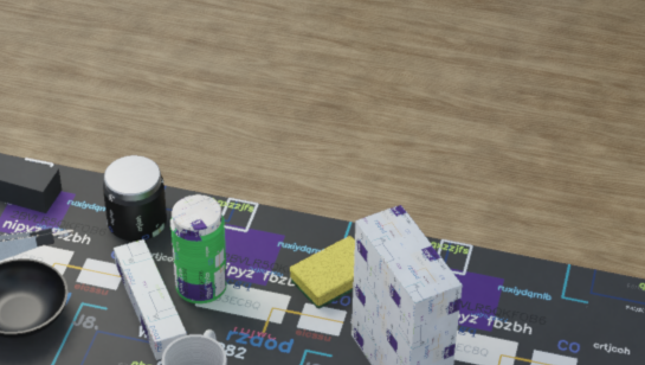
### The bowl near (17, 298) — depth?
~2.23 m

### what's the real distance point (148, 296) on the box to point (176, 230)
~0.11 m

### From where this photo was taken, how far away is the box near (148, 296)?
~2.19 m

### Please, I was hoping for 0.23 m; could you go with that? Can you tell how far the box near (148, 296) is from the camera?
~2.19 m

